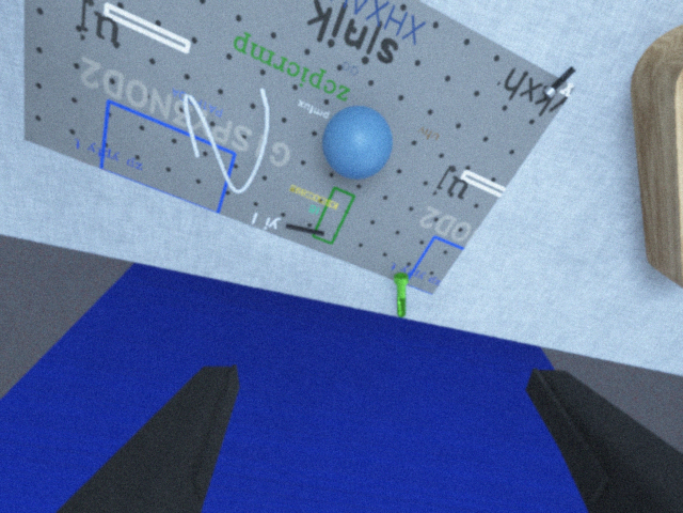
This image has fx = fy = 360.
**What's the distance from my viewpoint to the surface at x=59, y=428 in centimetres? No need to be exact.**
54 cm

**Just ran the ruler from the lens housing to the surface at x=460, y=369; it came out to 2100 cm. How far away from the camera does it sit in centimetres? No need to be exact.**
It looks closer to 86 cm, so I'd double-check that 2100 cm.

